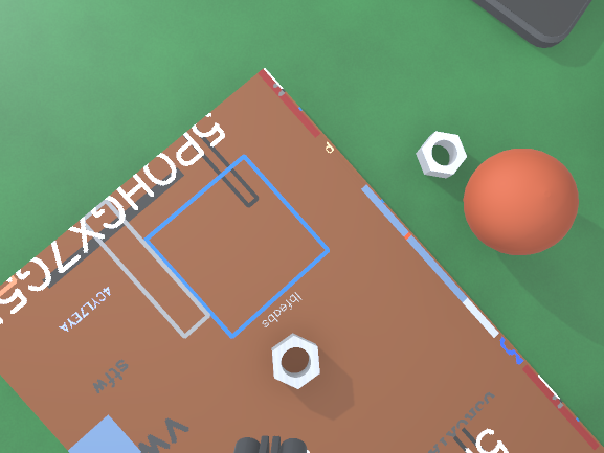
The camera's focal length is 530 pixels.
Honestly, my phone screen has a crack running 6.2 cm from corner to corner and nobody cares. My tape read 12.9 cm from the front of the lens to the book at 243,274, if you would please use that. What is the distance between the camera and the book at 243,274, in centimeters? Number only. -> 12.9
